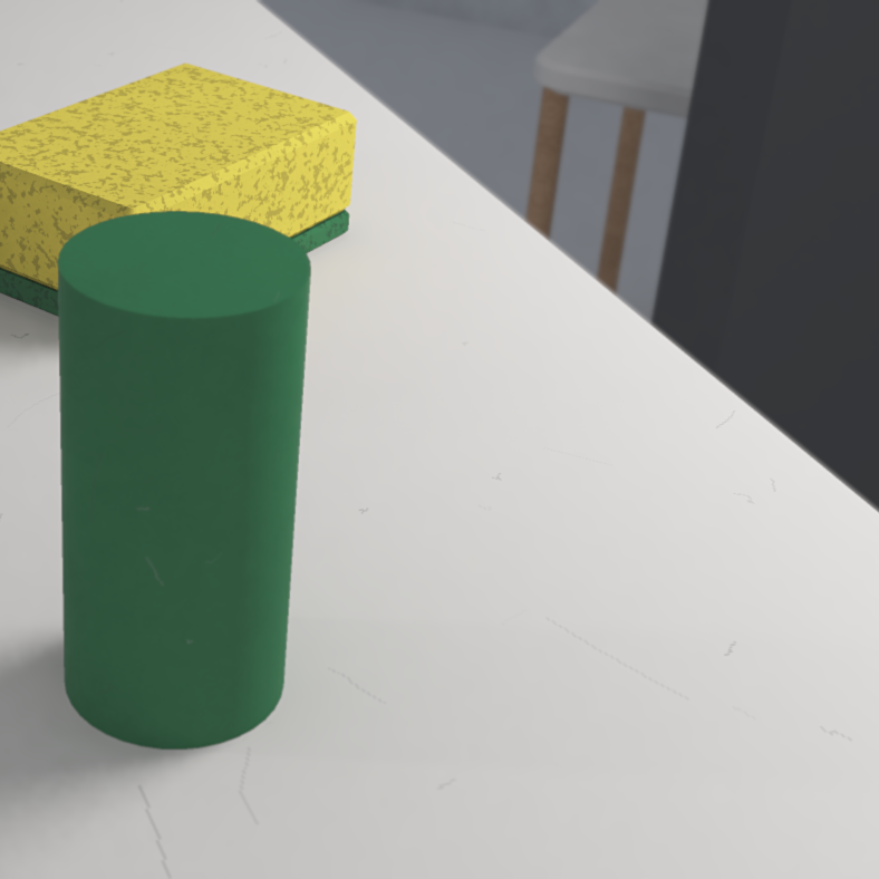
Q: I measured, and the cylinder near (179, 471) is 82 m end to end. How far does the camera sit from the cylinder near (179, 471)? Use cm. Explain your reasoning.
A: 82 m can't be right, so I'll go by the picture.
True size ≈ 8.2 cm
Opposite edges: (184, 211), (184, 749)
Size in pixels = 749 - 211 = 538 px
Focal length ≈ 1750 px
Distance = focal length * true size / size in pixels = 1750 * 8.2 / 538 = 26.7 cm
